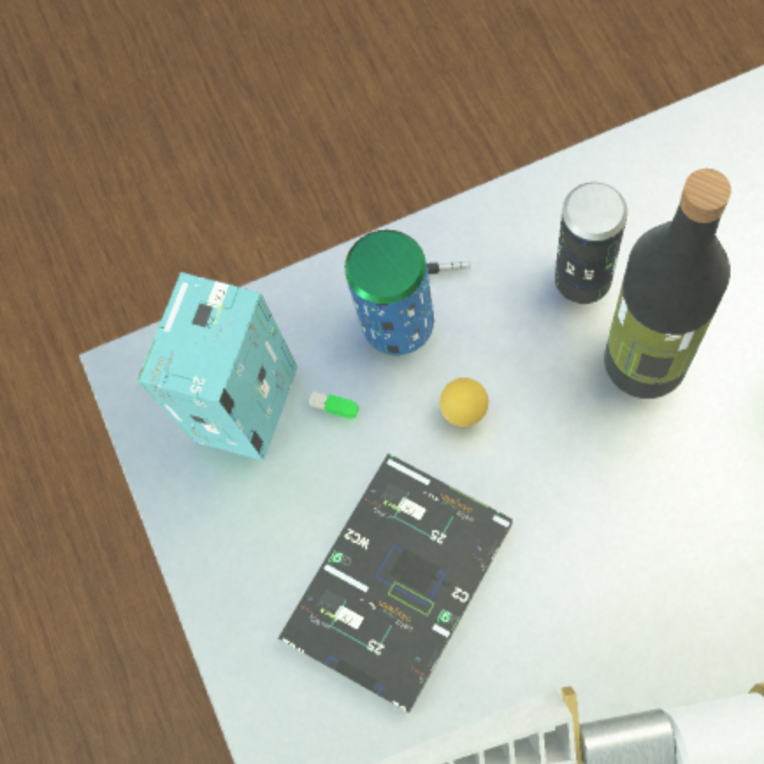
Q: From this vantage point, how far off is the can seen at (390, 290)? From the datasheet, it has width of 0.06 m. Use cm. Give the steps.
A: Actual span = 6.0 cm, as given
Edge pixels: (354, 301), (429, 283)
Span in the image = sqrt((429 - 354)^2 + (301 - 283)^2) = 77 px
Focal length: about 1080 px
Depth = focal length * actual span / span in the image = 1080 * 6.0 / 77 = 84.2 cm
